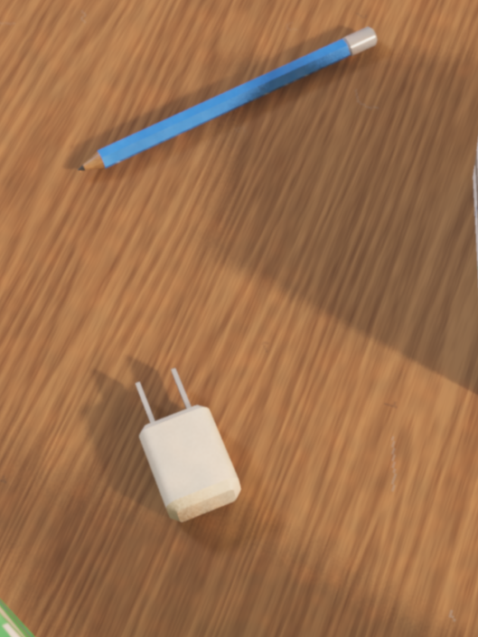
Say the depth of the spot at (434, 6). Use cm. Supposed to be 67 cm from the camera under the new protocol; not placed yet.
48 cm
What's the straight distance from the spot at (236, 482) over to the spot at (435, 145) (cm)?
16 cm
